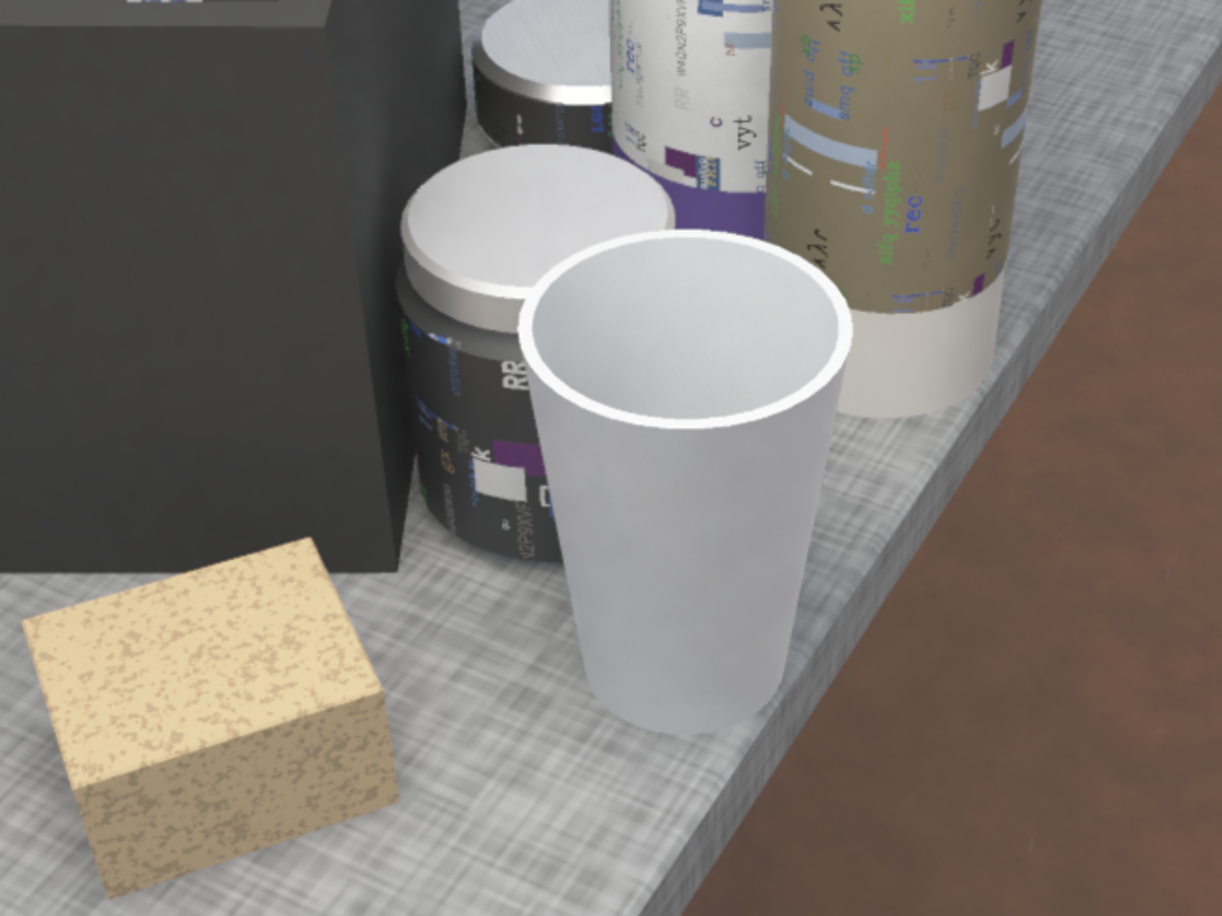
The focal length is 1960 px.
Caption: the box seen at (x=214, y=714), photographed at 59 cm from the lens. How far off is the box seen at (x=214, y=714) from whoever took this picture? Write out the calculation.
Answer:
Depth = 59.0 cm, as given
Answer: 59.0 cm
